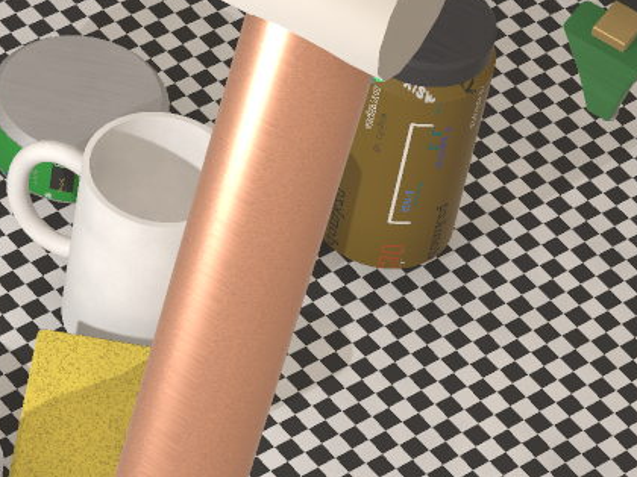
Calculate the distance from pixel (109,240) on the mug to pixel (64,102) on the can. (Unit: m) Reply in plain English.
Between pixel (109,240) on the mug and pixel (64,102) on the can, the distance is 0.13 meters.
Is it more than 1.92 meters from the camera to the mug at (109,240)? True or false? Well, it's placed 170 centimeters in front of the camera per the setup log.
false
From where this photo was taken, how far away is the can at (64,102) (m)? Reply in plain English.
The depth of the can at (64,102) is 1.82 meters.
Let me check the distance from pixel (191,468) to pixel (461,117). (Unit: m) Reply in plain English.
A string stretched from pixel (191,468) to pixel (461,117) would measure 0.45 meters.
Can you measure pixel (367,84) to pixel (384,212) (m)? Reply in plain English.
The direct distance between pixel (367,84) and pixel (384,212) works out to 0.54 meters.
